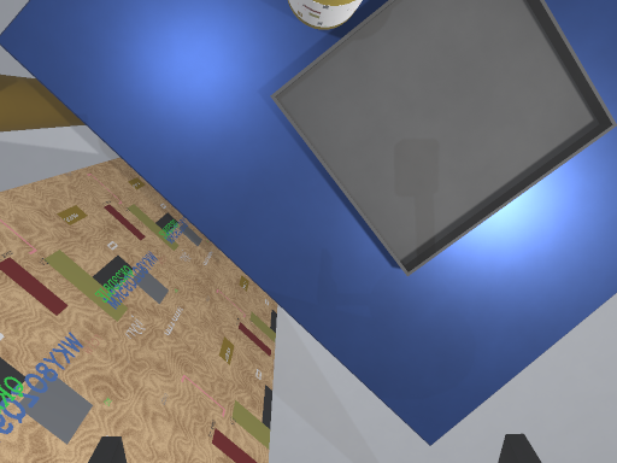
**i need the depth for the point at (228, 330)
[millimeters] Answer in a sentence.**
The range from the camera to the point at (228, 330) is 1049 millimetres.

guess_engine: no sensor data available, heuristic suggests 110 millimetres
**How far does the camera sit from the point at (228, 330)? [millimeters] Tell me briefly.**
The depth of the point at (228, 330) is 1049 millimetres.

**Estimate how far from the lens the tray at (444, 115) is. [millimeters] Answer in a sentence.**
Measured from the camera, the tray at (444, 115) is 448 millimetres away.

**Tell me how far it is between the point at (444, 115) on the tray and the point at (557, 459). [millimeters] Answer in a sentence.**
From the point at (444, 115) on the tray to the point at (557, 459) it is 1636 millimetres.

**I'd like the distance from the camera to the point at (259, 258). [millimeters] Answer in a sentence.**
The z-distance from the camera to the point at (259, 258) is 477 millimetres.

